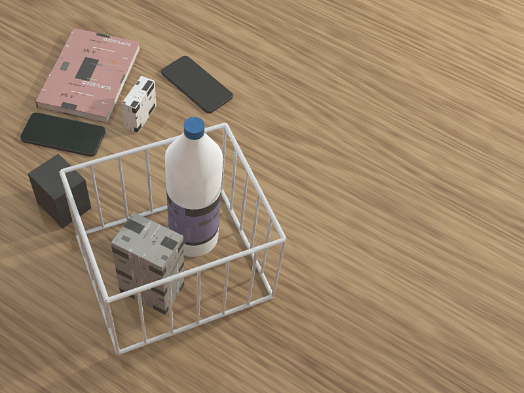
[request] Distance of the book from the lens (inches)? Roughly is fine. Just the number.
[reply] 57
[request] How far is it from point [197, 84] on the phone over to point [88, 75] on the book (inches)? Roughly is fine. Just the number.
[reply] 9
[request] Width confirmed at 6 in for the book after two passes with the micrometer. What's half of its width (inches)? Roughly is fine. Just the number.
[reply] 3
